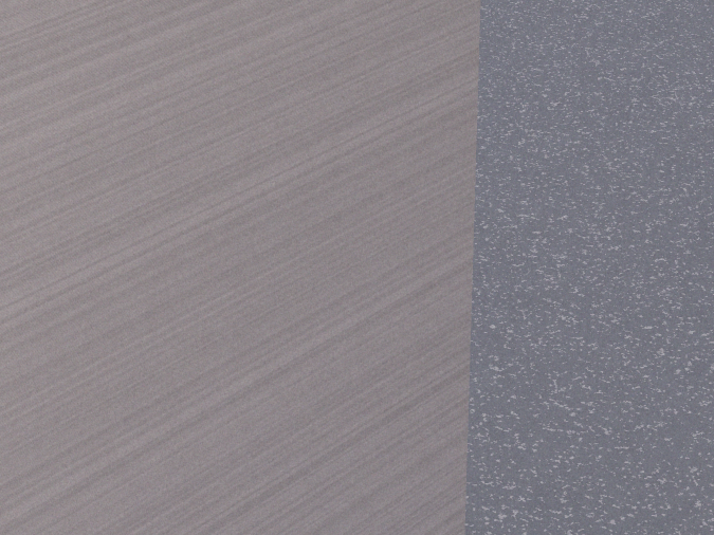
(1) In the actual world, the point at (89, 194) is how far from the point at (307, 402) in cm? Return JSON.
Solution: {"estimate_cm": 9.7}
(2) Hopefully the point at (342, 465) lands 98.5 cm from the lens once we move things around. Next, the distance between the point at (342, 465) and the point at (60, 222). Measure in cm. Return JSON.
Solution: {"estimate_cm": 12.5}
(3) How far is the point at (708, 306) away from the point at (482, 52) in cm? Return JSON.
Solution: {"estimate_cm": 101.4}
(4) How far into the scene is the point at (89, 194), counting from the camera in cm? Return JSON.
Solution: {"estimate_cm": 42.9}
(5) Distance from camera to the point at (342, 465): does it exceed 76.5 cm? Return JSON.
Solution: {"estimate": false}
